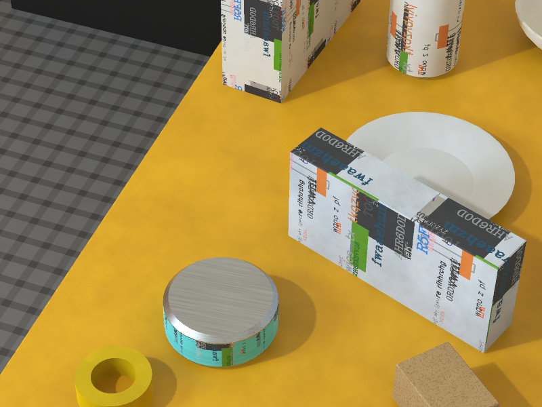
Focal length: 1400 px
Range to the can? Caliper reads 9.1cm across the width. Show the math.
Actual size = 9.1 cm (your figure)
Edges: (163, 312), (278, 312)
Apparent size = 278 - 163 = 115 px
Distance from the camera = focal length · actual size / apparent size = 1400 · 9.1 / 115 = 110.8 cm
